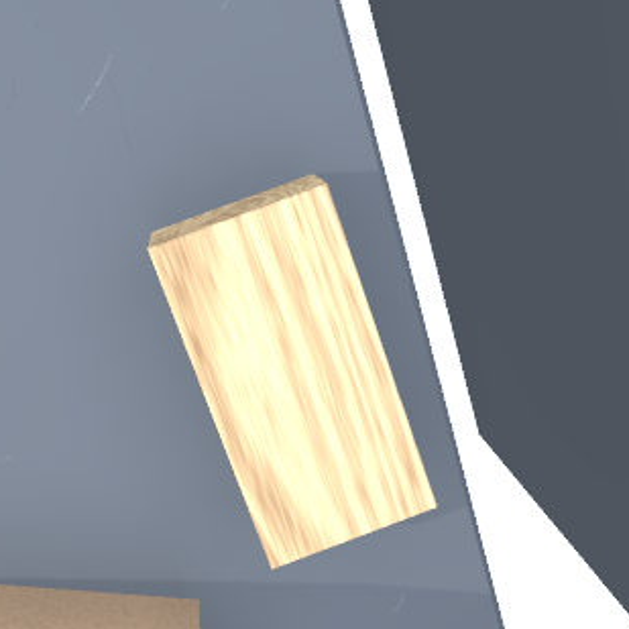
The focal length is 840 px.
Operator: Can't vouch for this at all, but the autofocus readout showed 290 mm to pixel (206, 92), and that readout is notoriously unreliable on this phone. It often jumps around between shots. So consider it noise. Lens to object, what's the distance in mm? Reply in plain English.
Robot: Approximately 228 mm.
